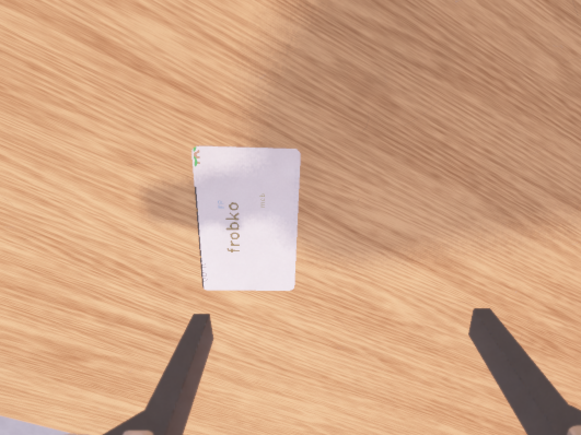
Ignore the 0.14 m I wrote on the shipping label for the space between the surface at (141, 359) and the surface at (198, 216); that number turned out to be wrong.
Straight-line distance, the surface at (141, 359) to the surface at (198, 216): 0.111 m.
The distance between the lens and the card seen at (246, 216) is 0.197 m.
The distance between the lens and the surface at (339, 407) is 0.263 m.
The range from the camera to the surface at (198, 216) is 0.196 m.
